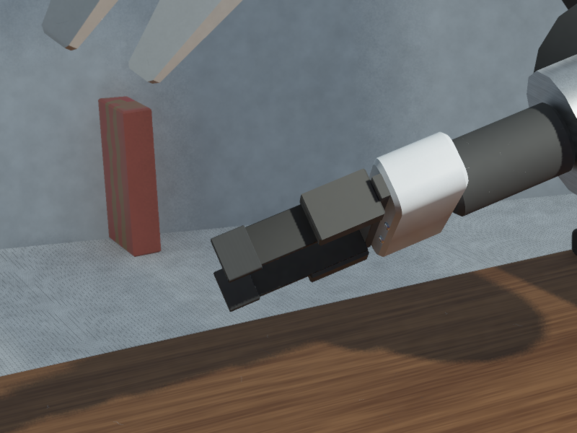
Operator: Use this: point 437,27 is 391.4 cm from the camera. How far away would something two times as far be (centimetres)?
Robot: That comes to 782.8 cm.
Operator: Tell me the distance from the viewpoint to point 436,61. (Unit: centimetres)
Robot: Depth: 394.3 cm.
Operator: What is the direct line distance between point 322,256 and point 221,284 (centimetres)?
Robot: It comes to 7.7 cm.
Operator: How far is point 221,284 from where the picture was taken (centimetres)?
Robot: 102.5 cm.
